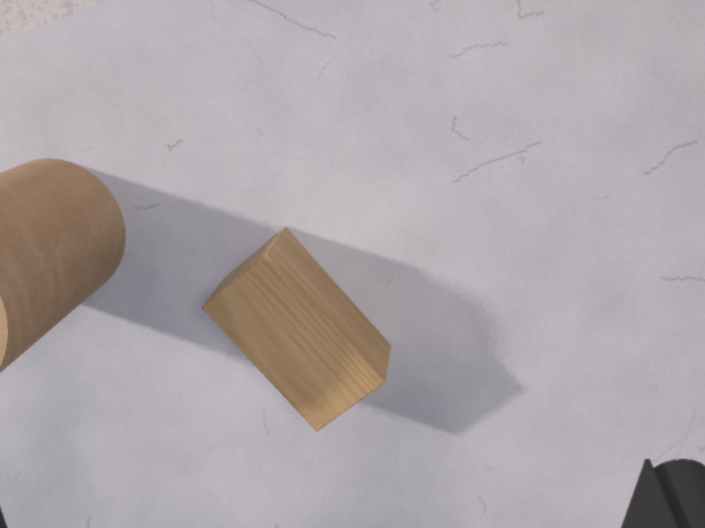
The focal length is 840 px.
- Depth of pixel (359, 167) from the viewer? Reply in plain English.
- Pixel (359, 167) sits 9.7 in from the camera.
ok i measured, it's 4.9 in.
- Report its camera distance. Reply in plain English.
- The camera is separated from pixel (359, 167) by 4.9 in.
